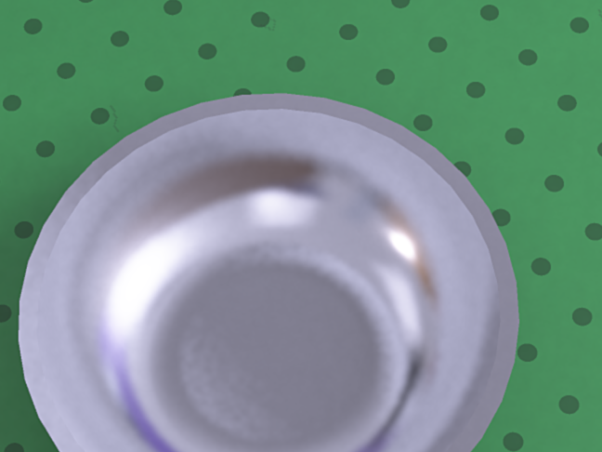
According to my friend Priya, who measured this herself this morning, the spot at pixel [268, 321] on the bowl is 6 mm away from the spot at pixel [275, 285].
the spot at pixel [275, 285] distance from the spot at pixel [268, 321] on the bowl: 6 mm
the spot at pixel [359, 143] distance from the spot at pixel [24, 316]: 56 mm
